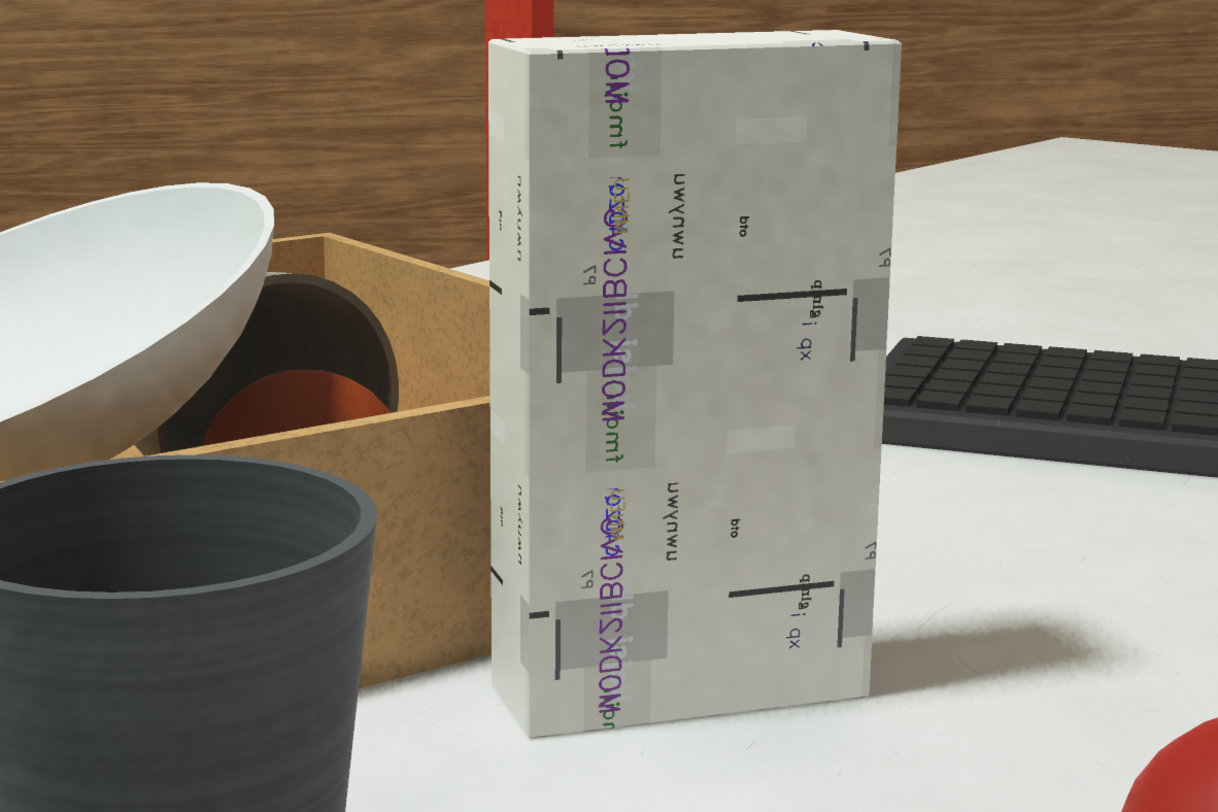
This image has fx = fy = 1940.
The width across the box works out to 10.2 centimetres.
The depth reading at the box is 48.7 centimetres.
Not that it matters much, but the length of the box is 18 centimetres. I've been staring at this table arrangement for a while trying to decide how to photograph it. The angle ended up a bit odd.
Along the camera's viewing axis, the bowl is 64.5 centimetres out.
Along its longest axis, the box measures 18 centimetres.
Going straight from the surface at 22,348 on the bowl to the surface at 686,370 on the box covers 25.6 centimetres.
